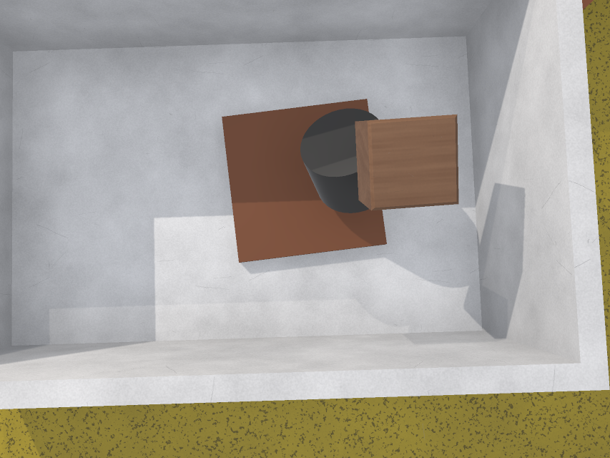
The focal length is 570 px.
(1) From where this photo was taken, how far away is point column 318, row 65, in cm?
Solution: Roughly 34.7 cm.
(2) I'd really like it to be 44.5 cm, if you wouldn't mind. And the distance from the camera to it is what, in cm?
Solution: Roughly 34.7 cm.
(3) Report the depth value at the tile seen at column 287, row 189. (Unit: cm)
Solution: Roughly 33.4 cm.
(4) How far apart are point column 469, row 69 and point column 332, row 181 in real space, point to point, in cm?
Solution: Roughly 12.6 cm.
